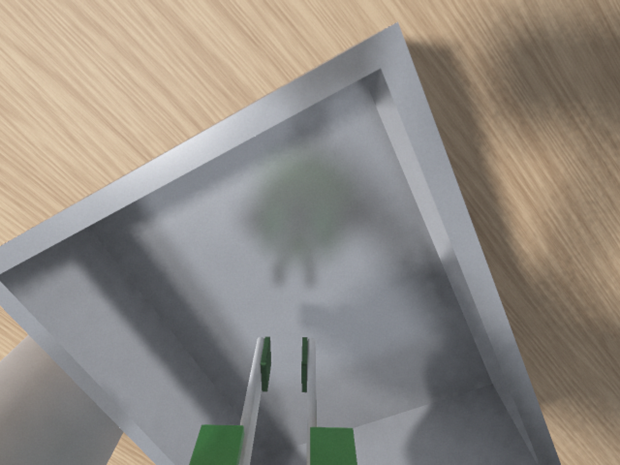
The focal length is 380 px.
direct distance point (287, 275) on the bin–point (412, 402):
11 centimeters
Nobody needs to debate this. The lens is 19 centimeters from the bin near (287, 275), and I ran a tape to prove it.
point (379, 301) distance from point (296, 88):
12.5 centimeters
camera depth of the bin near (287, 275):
19 centimeters
